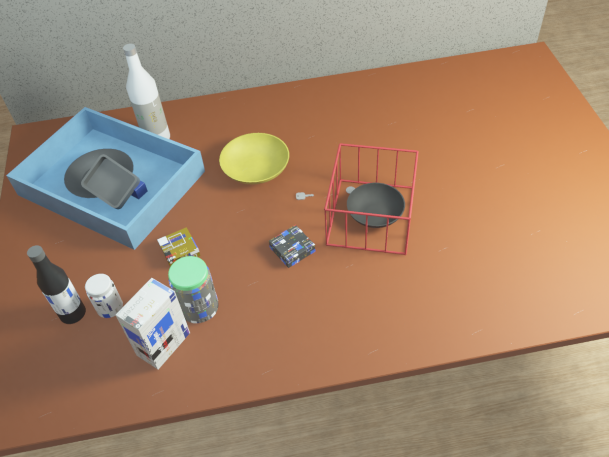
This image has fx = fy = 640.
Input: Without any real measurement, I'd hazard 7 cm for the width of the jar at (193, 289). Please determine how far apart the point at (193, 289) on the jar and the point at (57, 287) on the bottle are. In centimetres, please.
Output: ~29 cm
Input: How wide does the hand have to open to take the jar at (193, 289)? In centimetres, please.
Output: ~8 cm
